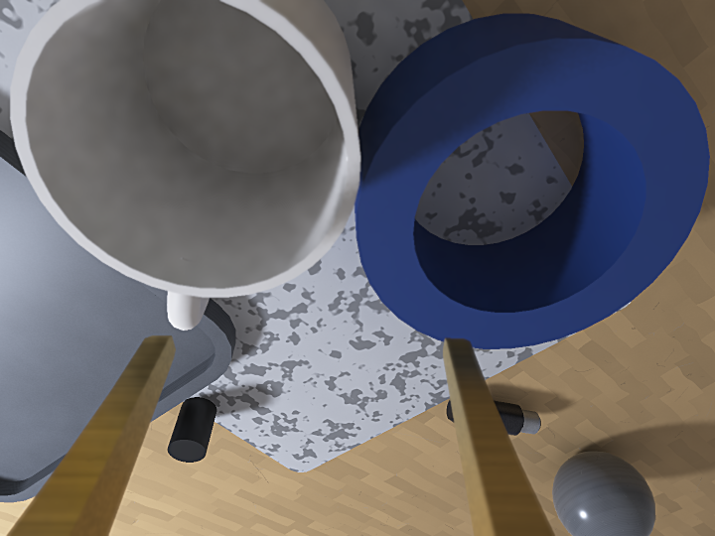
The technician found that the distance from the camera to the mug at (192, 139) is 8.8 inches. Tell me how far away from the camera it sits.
The depth is 8.8 inches.
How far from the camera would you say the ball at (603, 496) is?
The camera is 13.1 inches from the ball at (603, 496).
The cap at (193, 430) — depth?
12.2 inches from the camera.
